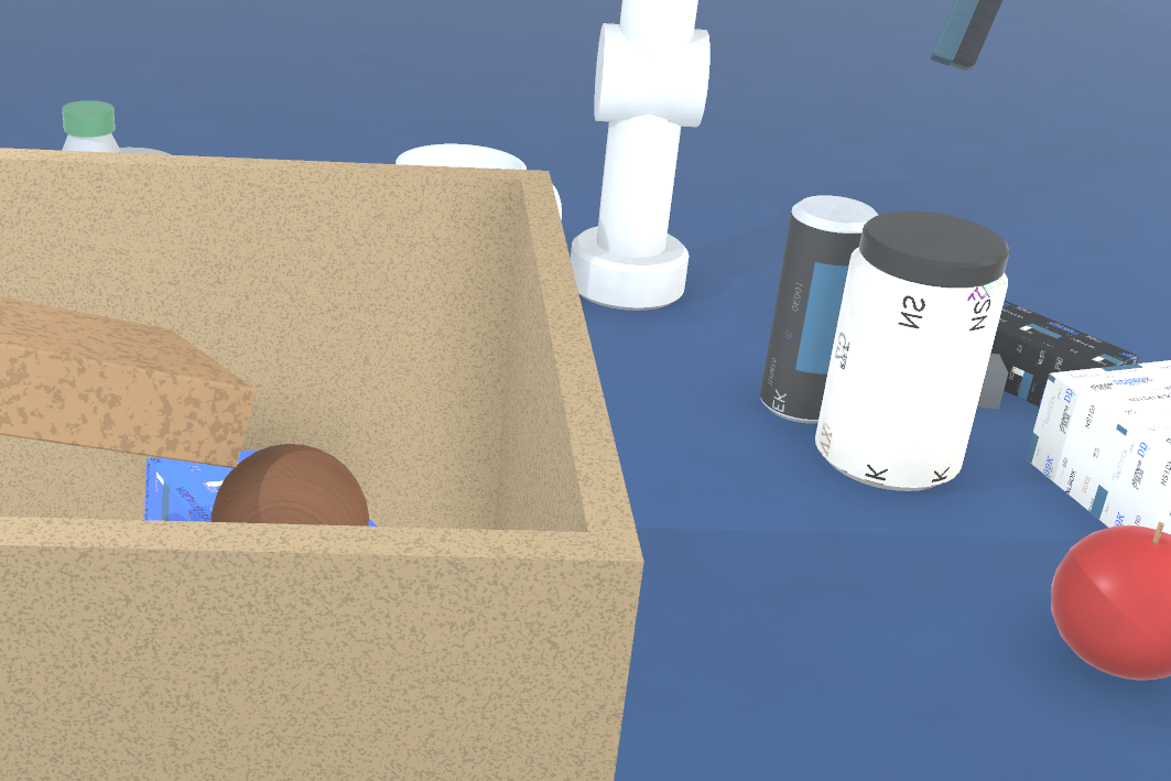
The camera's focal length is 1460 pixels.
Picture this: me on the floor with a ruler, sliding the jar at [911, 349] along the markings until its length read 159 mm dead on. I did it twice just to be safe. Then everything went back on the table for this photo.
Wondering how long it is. 159 mm.
